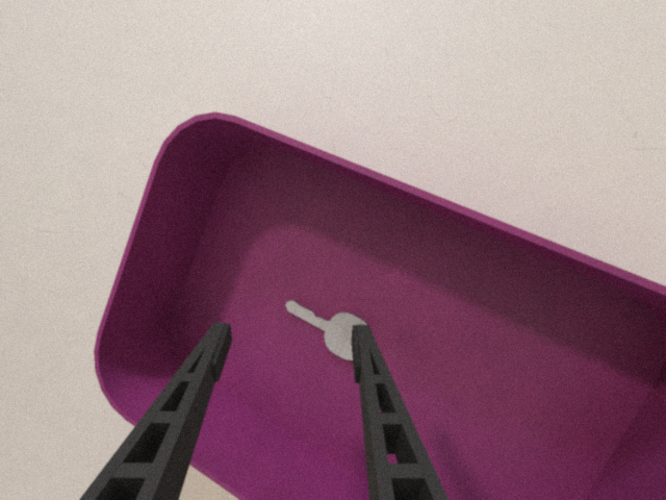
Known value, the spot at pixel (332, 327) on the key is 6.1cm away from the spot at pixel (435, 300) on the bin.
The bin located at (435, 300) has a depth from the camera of 19.3cm.
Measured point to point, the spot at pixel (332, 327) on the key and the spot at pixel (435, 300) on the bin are 6.1cm apart.
